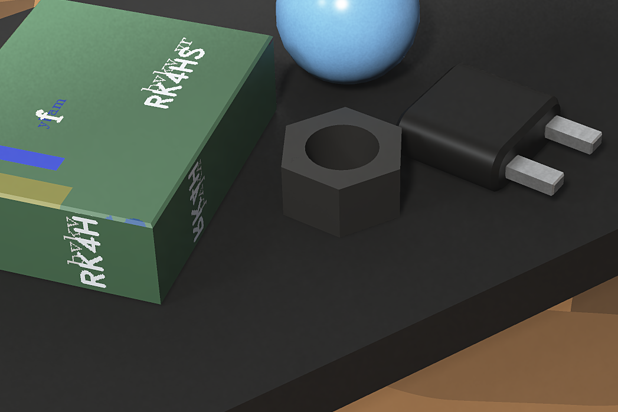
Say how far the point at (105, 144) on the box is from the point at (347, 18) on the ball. About 8.3 cm, straight-line.
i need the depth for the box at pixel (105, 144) Estimated at 47.8 cm.
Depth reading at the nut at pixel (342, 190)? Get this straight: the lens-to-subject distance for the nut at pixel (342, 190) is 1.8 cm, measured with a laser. Roughly 47.8 cm. The 1.8 cm figure must have the wrong number or unit.
